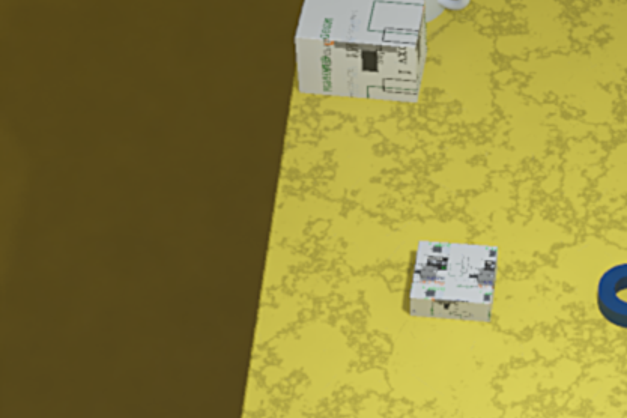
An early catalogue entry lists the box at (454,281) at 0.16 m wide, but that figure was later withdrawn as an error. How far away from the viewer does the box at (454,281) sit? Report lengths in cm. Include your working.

Actual span: about 7.4 cm
Endpoints: (413, 278), (494, 284)
Span in pixels = sqrt((494 - 413)^2 + (284 - 278)^2) = 81 px
Focal length: about 2450 px
Depth = focal length * actual span / span in pixels = 2450 * 7.4 / 81 = 223.8 cm
